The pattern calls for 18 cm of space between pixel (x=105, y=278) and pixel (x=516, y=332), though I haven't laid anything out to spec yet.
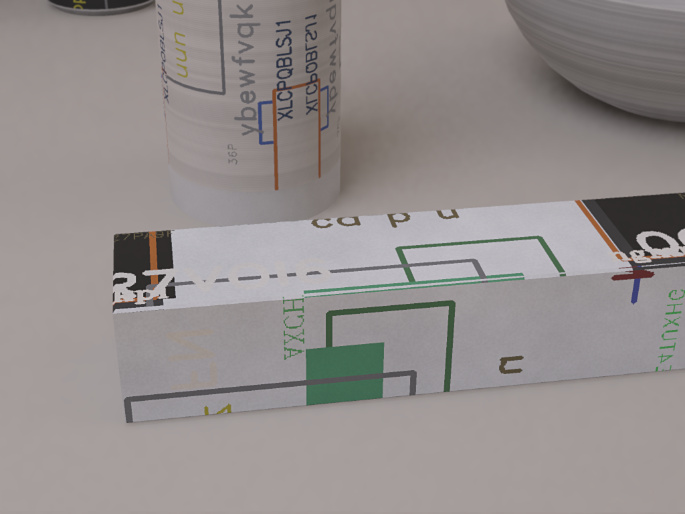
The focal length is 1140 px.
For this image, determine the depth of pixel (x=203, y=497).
It's roughly 29.3 cm from the lens.
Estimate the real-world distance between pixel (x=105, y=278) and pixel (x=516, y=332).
Looks like 14.5 cm.
